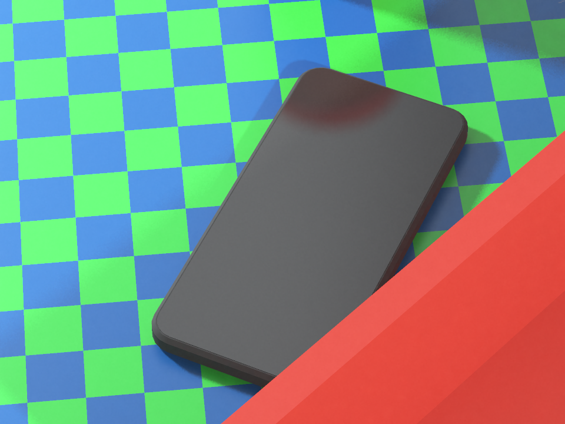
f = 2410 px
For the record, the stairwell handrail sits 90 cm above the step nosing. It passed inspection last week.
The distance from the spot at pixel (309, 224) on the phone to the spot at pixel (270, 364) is 6 cm.
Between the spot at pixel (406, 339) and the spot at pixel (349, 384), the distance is 3 cm.
